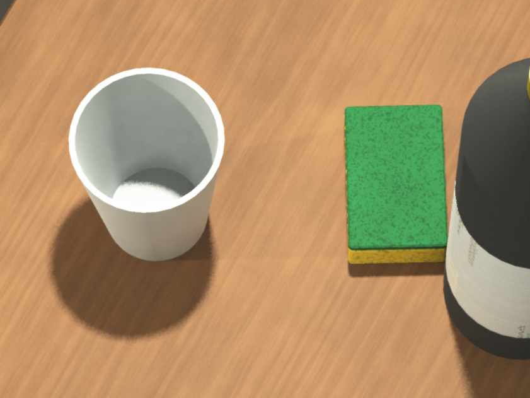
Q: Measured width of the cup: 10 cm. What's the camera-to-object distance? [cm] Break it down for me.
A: Real span = 10.0 cm (from the question)
Edges: (90, 196), (222, 123)
Apparent span = sqrt((222 - 90)**2 + (196 - 123)**2) = 151 px
Focal length ~ 3000 px
Depth = focal length * real span / apparent span = 3000 * 10.0 / 151 = 198.7 cm
